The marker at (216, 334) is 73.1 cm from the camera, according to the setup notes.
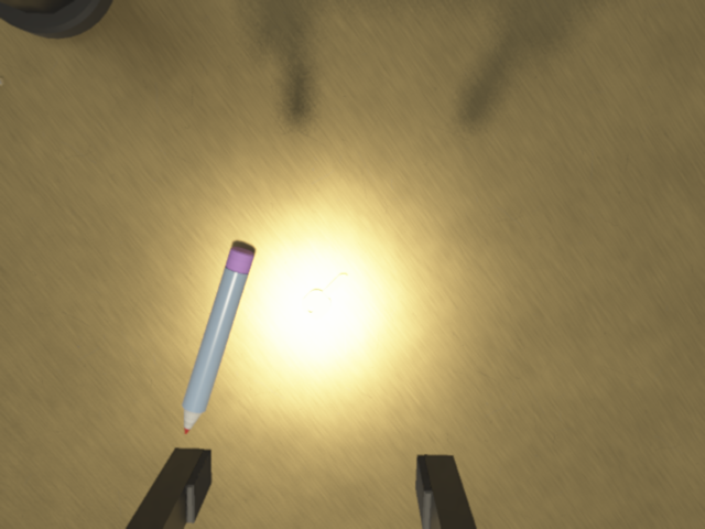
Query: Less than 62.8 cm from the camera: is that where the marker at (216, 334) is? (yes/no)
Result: No
